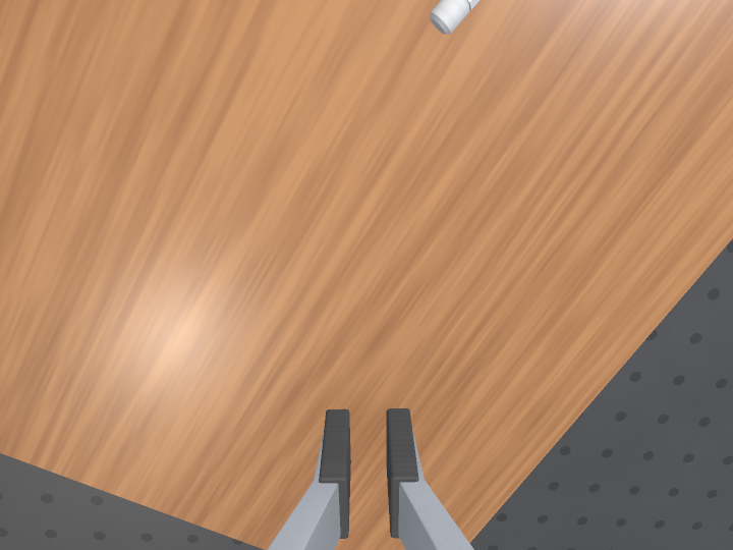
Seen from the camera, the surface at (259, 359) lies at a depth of 16.5 centimetres.
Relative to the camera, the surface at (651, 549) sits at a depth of 21.2 centimetres.
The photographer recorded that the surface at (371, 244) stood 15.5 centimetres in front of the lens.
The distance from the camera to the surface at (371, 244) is 15.5 centimetres.
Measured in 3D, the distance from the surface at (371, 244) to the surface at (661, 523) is 17.1 centimetres.
